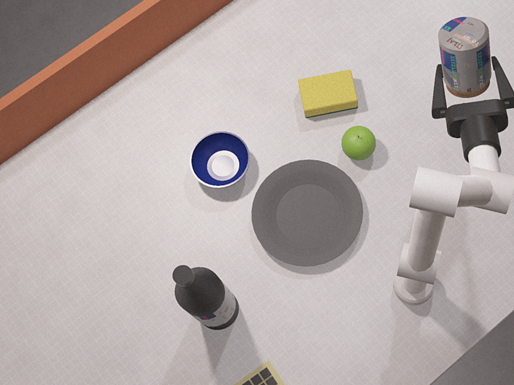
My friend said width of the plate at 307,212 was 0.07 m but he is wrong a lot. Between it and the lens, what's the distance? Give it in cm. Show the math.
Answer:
Actual size ≈ 21.0 cm
Opposite edges: (268, 252), (346, 174)
Apparent size = √((346 − 268)² + (252 − 174)²) = 110 px
Focal length ≈ 810 px
Depth = focal length × actual size ÷ apparent size = 810 × 21.0 ÷ 110 = 154.6 cm
